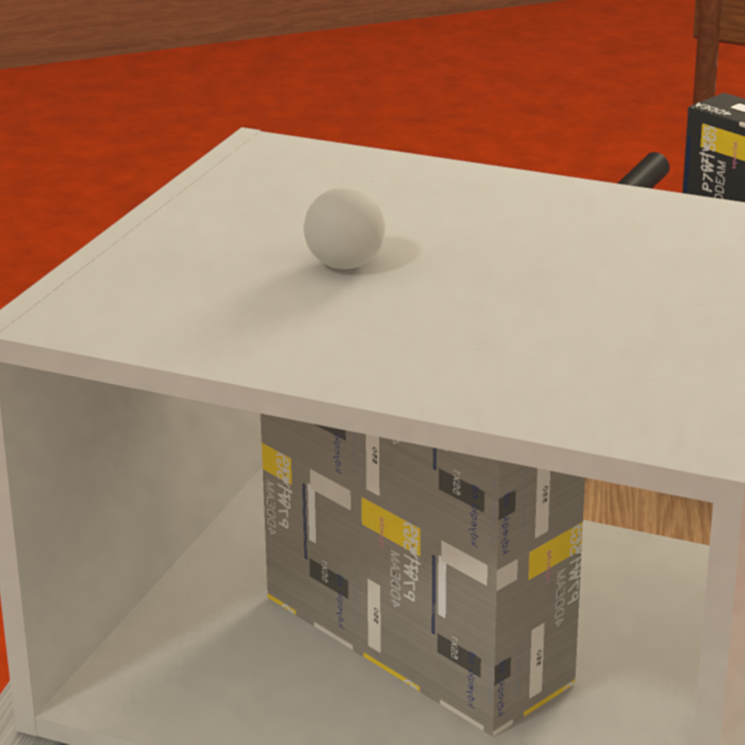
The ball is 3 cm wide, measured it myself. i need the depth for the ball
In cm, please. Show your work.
Real size: about 3.0 cm (from the question)
Opposite edges: (316, 256), (373, 199)
Size in pixels = sqrt((373 - 316)^2 + (256 - 199)^2) = 81 px
Focal length: about 1970 px
Depth = focal length * real size / size in pixels = 1970 * 3.0 / 81 = 73.0 cm
